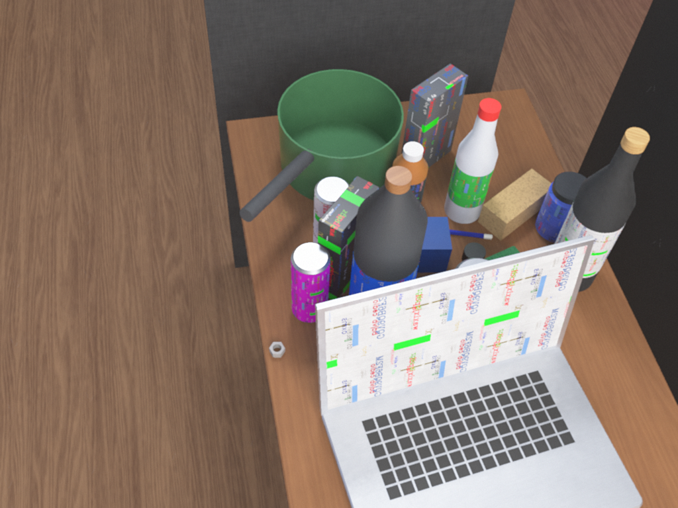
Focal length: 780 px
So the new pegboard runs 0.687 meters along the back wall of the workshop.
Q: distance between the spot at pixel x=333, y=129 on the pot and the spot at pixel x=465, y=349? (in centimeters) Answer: about 50.4 cm
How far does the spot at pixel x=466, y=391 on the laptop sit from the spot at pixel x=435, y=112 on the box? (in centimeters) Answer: about 43.4 cm
